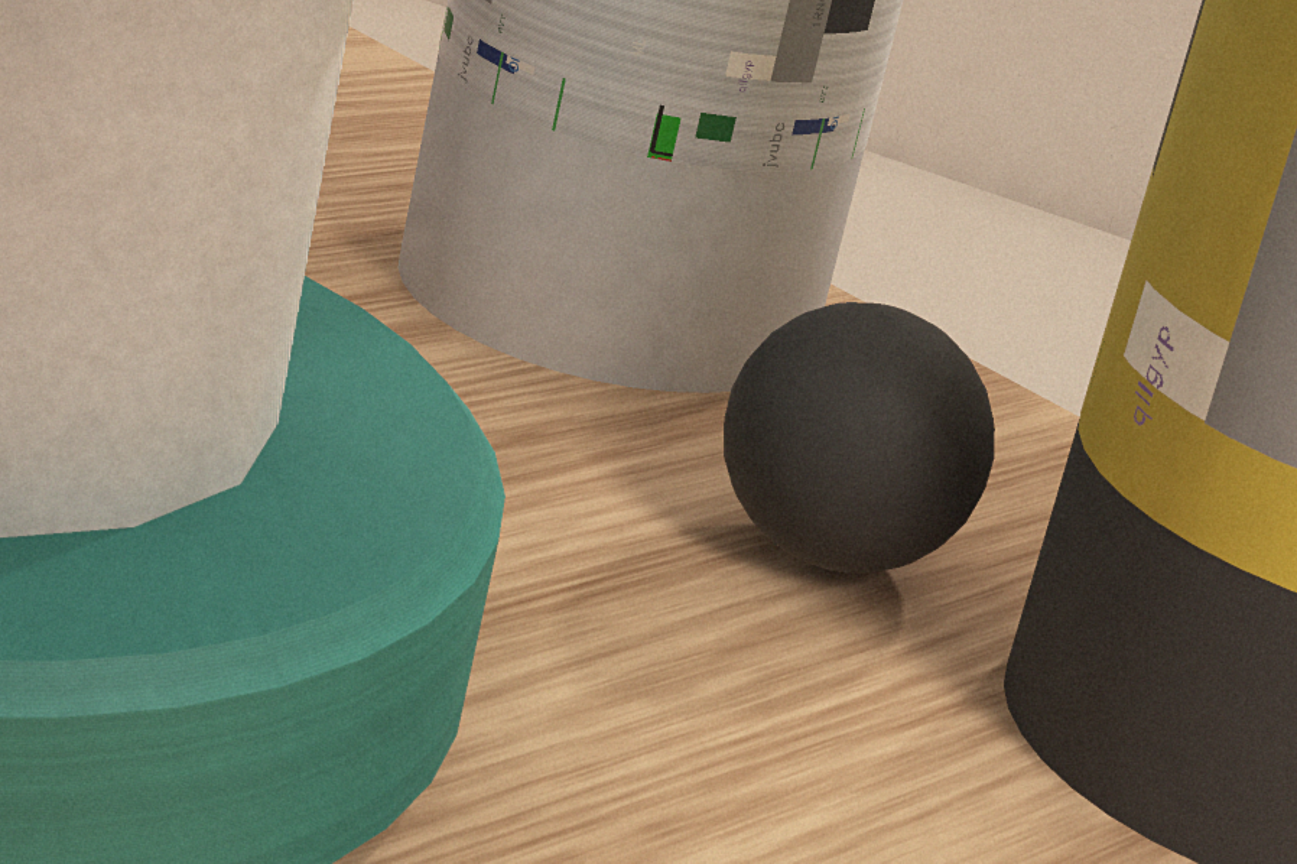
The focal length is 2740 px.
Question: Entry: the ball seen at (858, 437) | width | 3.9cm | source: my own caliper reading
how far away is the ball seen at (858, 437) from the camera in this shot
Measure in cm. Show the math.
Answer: Real size = 3.9 cm, as given
Endpoints: (724, 437), (994, 437)
Apparent size = 994 − 724 = 270 px
Distance from the camera = focal length × real size ÷ apparent size = 2740 × 3.9 ÷ 270 = 39.6 cm
